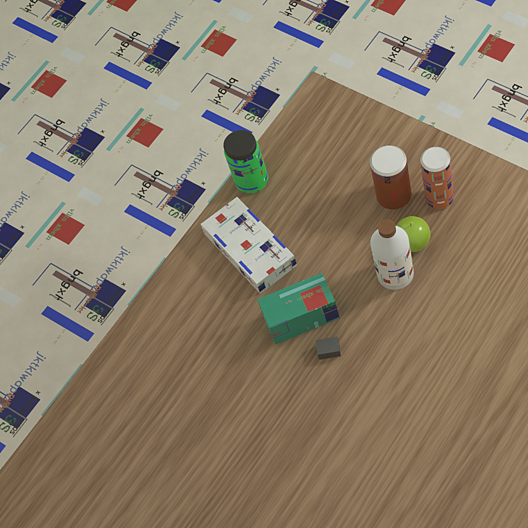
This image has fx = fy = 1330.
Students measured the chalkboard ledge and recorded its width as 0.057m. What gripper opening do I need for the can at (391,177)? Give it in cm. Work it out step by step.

Depth ≈ 238.8 cm
Edges: (373, 180), (408, 174)
Size in pixels = √((408 − 373)² + (180 − 174)²) = 36 px
Real size = depth × size in pixels ÷ focal length = 238.8 × 36 ÷ 1330 = 6.5 cm
